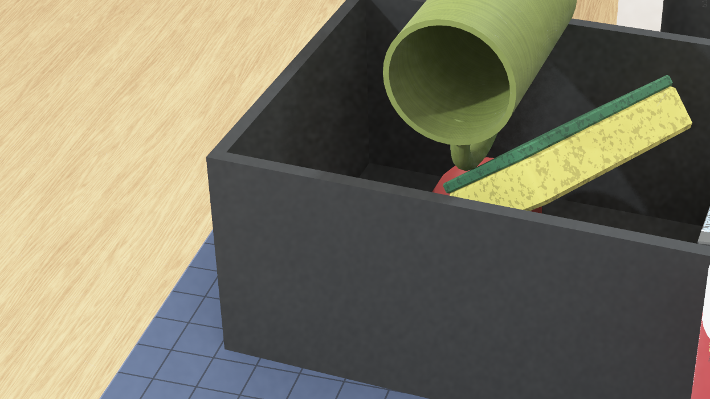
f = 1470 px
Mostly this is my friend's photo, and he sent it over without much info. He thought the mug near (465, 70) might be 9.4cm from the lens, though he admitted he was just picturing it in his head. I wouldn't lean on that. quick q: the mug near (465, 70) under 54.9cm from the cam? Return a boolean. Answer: False
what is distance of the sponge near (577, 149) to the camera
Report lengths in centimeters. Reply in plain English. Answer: Roughly 72.1cm from the viewpoint.
